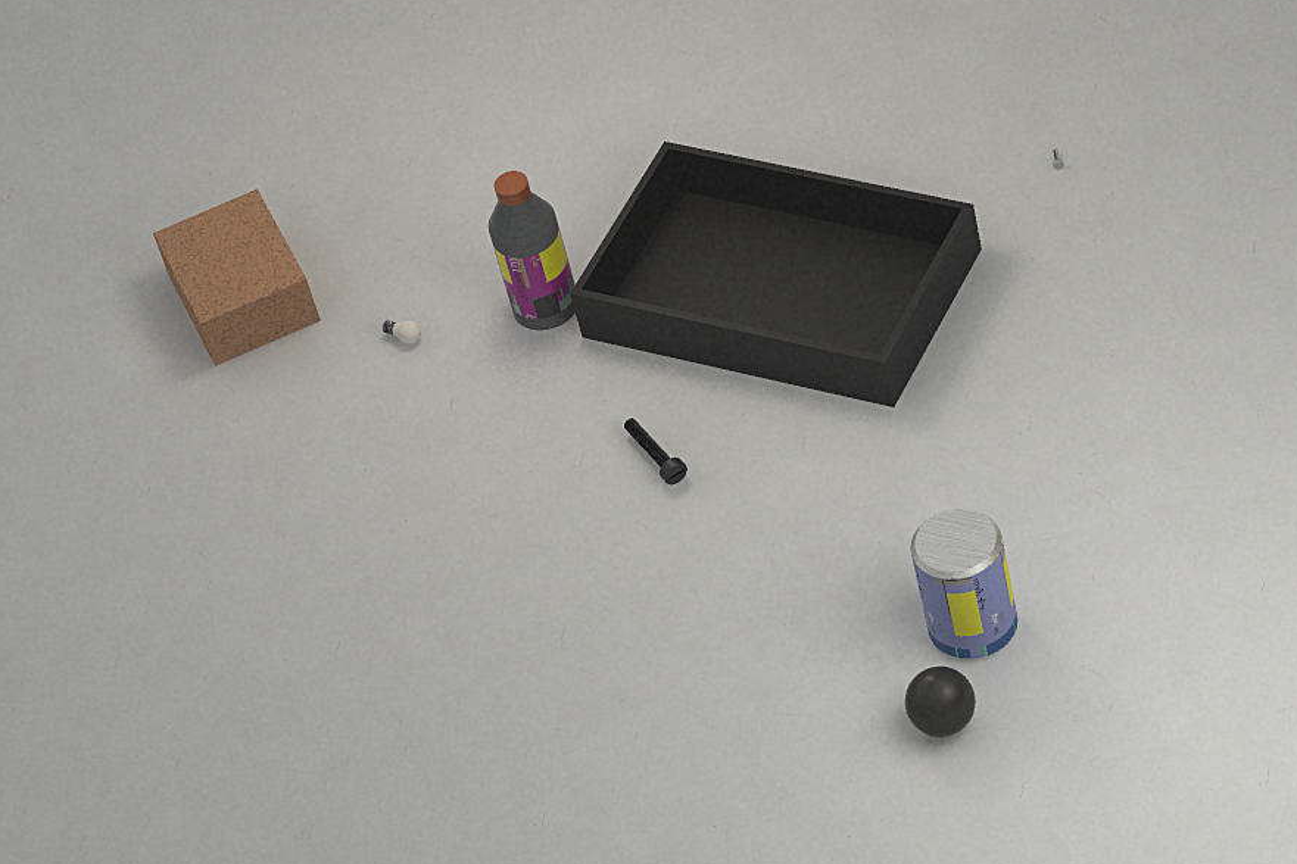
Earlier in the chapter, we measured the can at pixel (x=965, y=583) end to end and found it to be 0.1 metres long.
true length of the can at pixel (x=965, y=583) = 0.1 metres
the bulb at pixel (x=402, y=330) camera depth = 3.3 metres
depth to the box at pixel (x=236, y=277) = 3.32 metres
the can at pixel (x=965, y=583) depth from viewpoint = 2.96 metres
